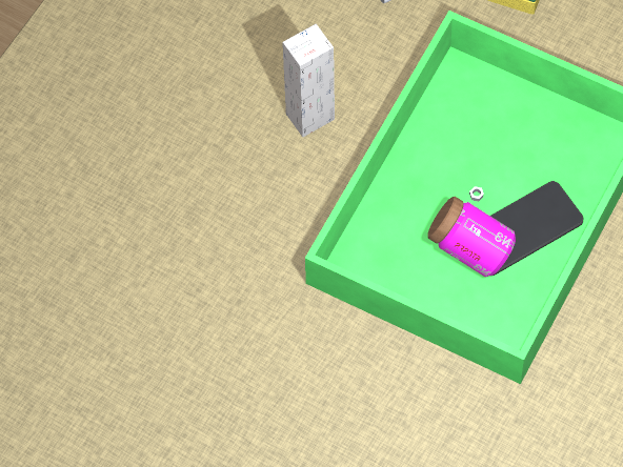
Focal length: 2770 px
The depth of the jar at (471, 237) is 11.2 ft.
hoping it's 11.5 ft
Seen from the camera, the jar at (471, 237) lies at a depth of 11.2 ft.
